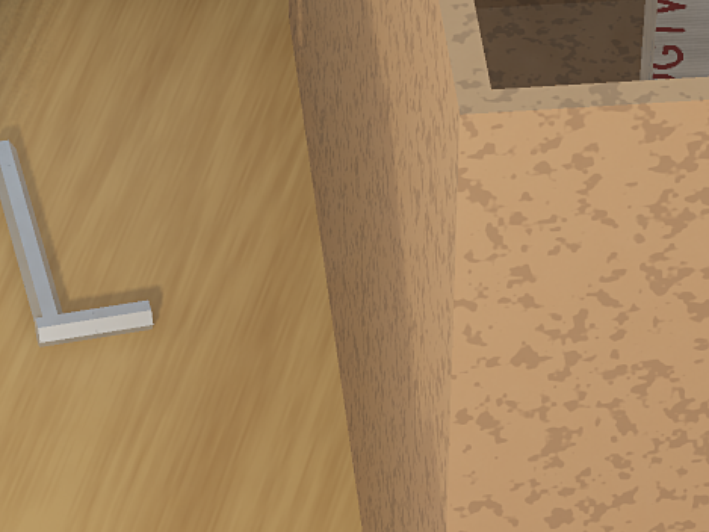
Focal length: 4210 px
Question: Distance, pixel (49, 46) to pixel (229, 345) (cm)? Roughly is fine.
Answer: 11 cm.

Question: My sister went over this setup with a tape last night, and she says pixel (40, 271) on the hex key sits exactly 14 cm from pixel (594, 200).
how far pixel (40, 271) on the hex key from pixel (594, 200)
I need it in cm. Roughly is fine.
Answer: 14 cm.

